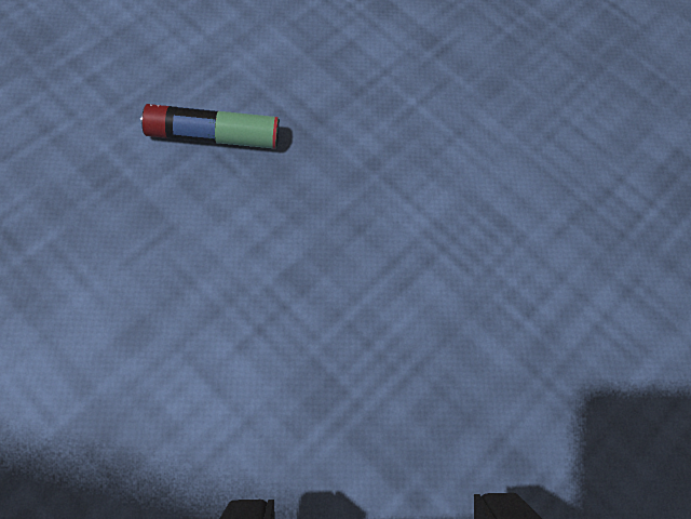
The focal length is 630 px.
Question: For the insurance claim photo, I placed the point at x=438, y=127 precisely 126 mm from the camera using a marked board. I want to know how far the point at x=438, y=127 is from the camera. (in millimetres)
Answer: 126 mm.

